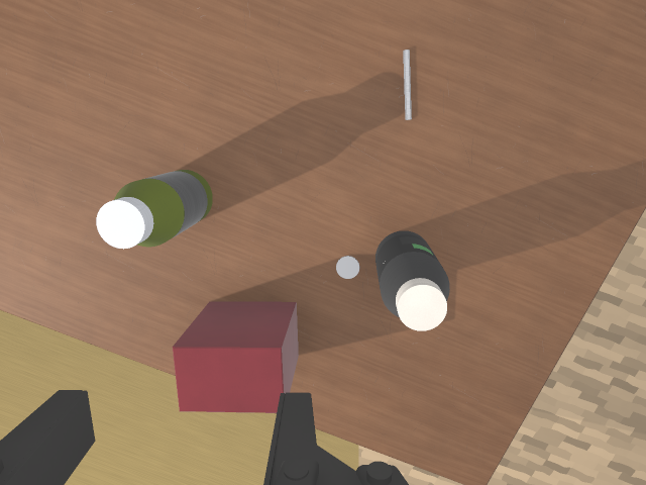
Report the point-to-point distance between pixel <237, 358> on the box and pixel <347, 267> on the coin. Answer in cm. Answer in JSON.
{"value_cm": 12.2}
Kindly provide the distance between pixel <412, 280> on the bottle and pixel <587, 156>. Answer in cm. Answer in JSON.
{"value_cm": 19}
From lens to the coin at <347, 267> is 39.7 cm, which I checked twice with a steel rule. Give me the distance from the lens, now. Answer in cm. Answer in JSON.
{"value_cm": 39.7}
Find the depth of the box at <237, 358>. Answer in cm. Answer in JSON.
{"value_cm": 32.8}
